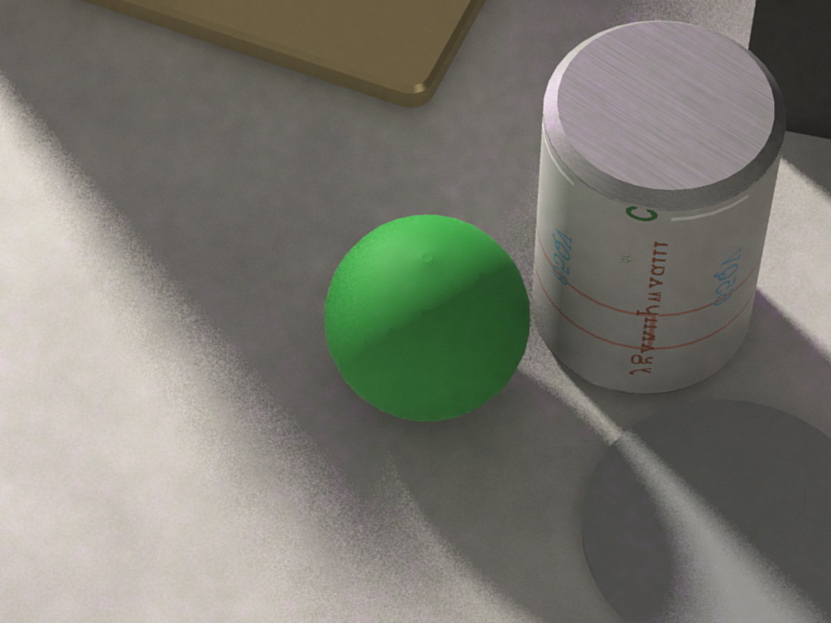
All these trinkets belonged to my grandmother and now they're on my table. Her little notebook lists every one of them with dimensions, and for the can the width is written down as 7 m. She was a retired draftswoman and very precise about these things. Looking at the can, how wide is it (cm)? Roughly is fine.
That 7 m doesn't fit this picture. I'd estimate 7 centimetres.

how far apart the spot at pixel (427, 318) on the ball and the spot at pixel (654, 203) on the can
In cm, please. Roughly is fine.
8 centimetres

